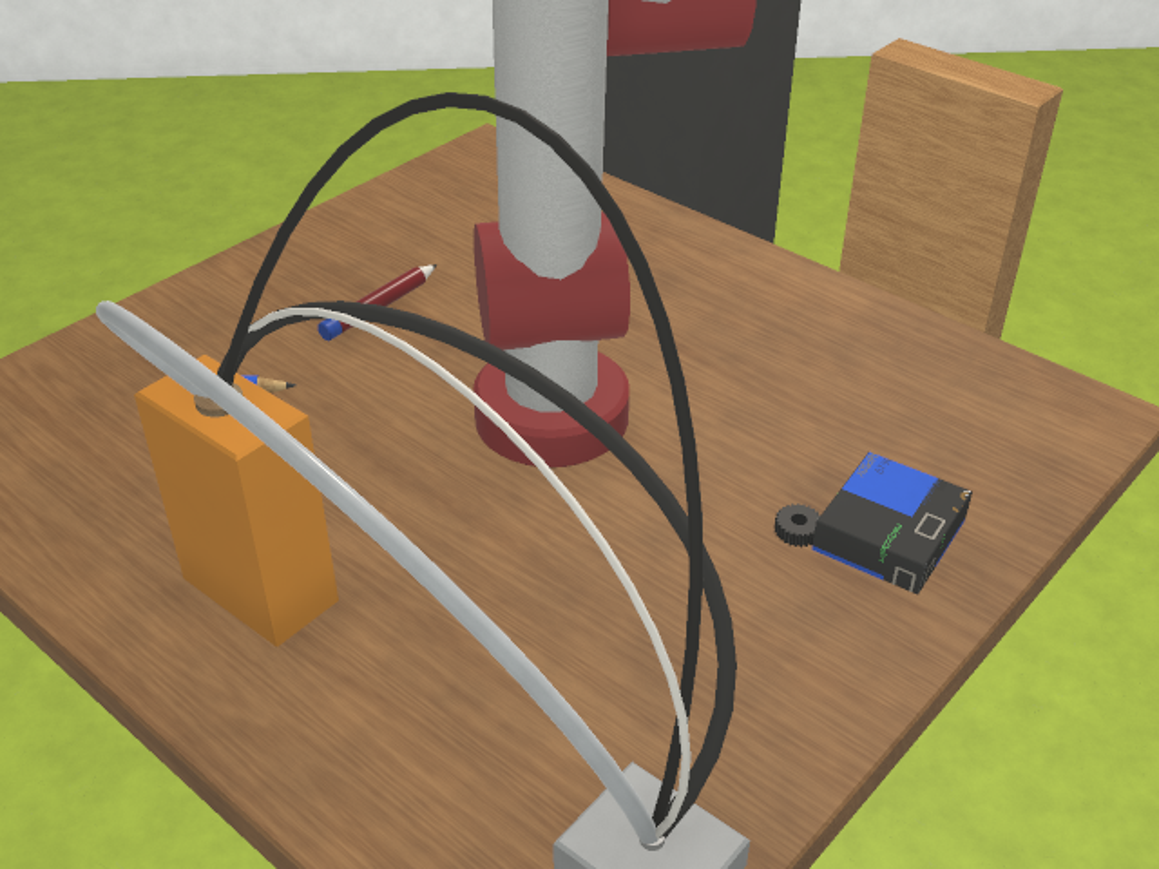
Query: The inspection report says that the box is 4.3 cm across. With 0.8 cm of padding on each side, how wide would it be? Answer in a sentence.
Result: It works out to 5.9 cm.
